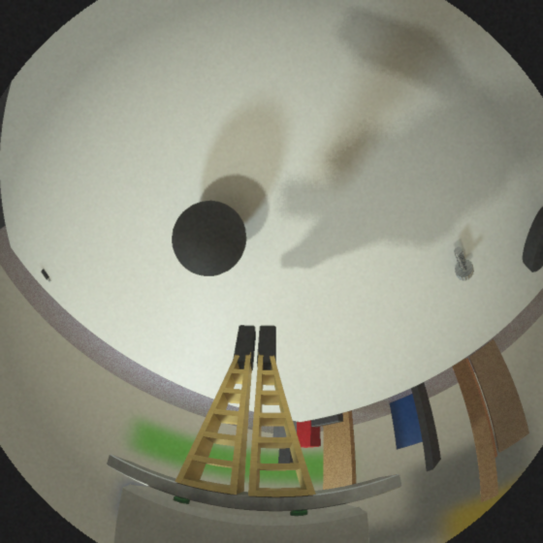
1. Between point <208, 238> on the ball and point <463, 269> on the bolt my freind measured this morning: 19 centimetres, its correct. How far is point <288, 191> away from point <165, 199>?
8.1 centimetres.
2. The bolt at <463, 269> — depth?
11.2 centimetres.
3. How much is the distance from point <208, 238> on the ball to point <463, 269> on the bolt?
19 centimetres.
